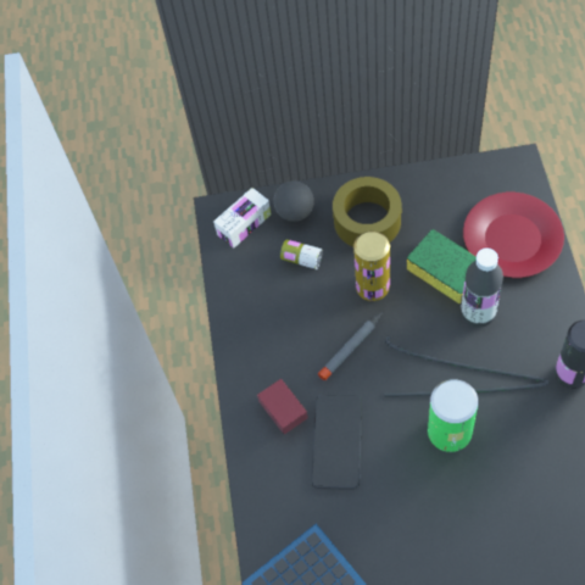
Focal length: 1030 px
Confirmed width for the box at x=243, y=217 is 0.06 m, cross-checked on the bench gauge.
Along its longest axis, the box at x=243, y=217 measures 0.12 m.
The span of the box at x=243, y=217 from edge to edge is 0.06 m.
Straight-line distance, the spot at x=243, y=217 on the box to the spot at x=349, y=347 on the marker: 0.34 m.
